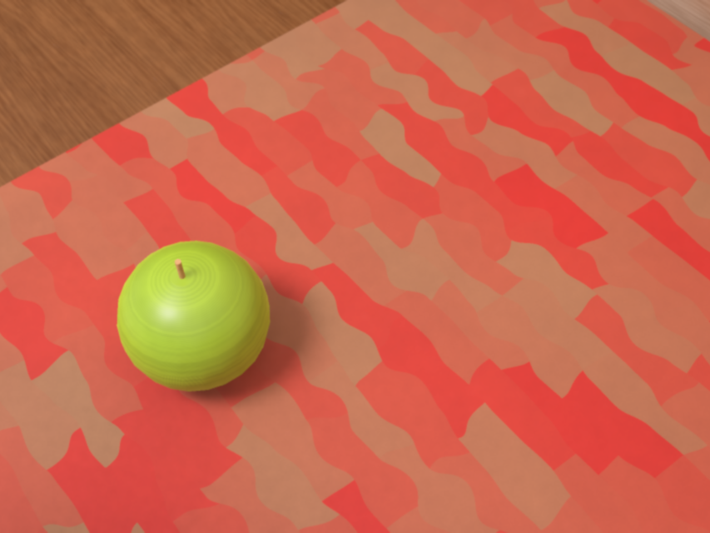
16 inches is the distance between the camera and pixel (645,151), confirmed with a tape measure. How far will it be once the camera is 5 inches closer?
11 inches
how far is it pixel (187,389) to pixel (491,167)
Roughly 6.5 inches
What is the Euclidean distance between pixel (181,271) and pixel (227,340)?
Roughly 1.1 inches
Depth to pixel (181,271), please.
Roughly 12.2 inches
